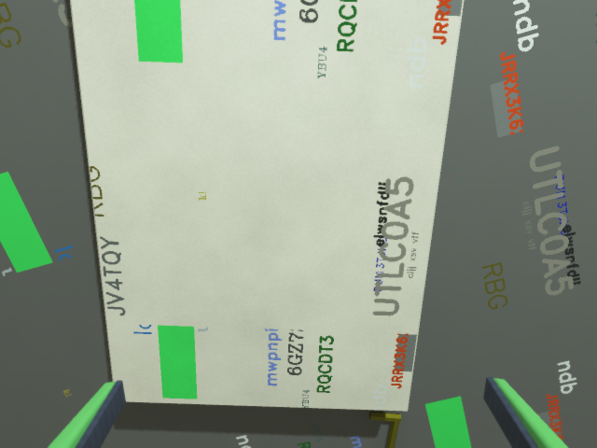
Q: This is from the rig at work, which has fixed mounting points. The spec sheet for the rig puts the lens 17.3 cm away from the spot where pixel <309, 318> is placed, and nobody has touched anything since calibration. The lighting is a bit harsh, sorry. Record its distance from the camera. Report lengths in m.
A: 0.173 m from the camera.
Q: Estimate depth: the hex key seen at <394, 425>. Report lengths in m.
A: It's 0.216 m away.
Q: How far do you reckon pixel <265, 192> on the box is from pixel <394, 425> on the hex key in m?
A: Straight line: 0.141 m.
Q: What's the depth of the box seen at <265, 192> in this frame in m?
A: The camera is 0.157 m from the box seen at <265, 192>.
